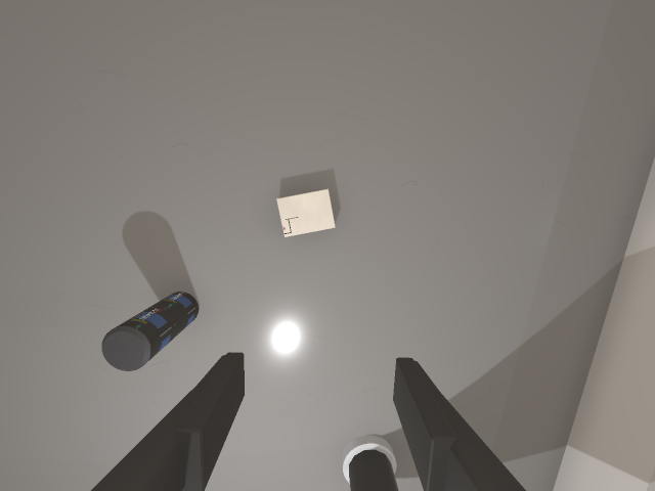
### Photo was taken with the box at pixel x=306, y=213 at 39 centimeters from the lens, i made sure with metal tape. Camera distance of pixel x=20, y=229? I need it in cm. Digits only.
41.1

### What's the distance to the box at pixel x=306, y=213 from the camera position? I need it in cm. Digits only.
39

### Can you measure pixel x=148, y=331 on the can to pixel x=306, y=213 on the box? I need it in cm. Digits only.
23.3

